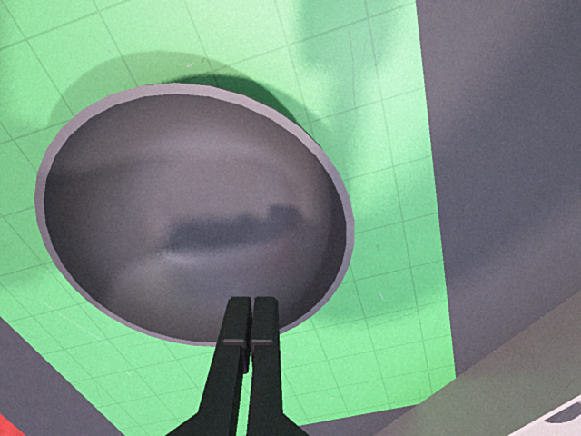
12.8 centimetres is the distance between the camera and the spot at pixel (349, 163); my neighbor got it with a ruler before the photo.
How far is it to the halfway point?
6.4 centimetres
